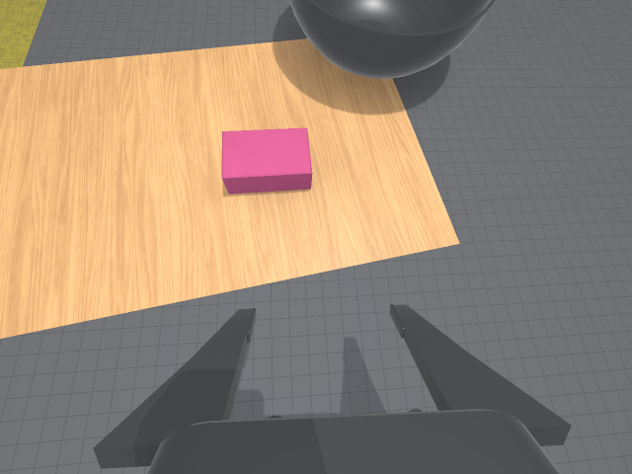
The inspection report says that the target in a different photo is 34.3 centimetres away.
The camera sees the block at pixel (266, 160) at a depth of 23.1 centimetres.
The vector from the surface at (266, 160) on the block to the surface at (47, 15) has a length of 30.6 centimetres.
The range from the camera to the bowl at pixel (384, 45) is 22.4 centimetres.
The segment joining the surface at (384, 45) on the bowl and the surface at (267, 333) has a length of 23.3 centimetres.
